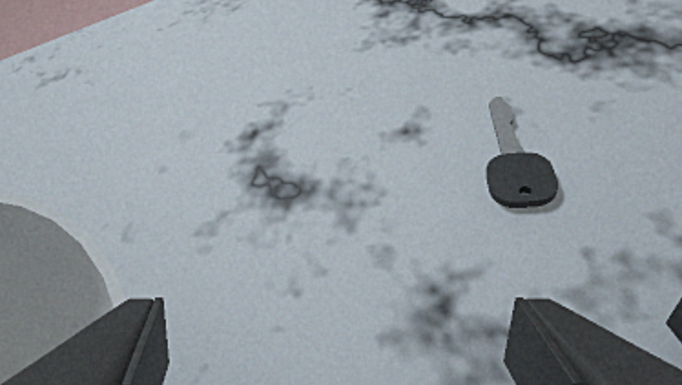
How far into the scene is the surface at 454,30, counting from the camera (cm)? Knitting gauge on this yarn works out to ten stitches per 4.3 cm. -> Around 24.5 cm
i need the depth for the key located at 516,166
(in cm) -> Around 18.4 cm
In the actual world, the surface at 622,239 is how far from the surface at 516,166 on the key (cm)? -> Around 3.8 cm
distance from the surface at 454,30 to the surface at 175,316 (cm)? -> Around 17.7 cm
